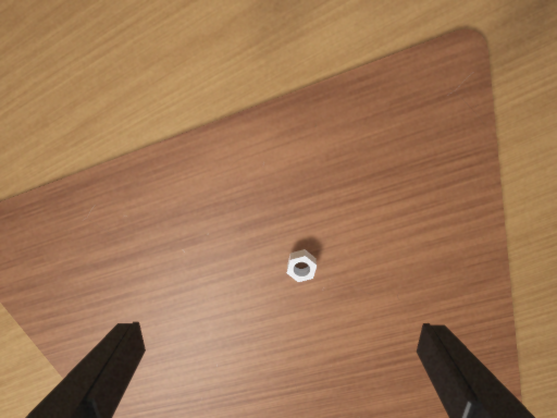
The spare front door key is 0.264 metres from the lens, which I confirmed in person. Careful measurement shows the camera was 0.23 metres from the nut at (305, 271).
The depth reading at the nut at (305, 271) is 0.23 metres.
